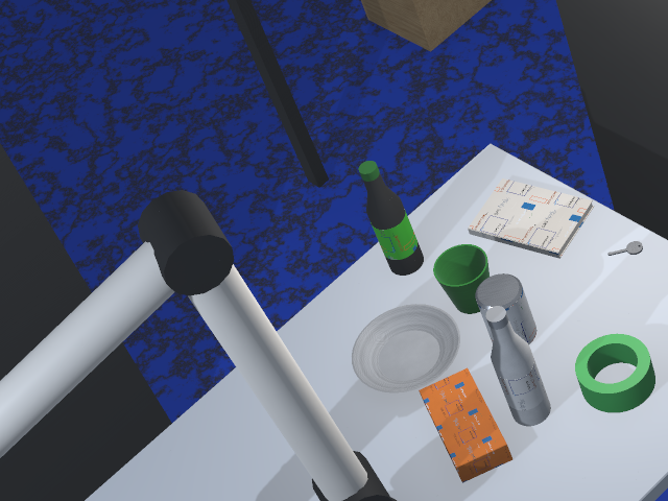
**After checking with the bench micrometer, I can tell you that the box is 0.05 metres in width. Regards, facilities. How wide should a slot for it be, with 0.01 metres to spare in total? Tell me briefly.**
That would be 0.06 metres.

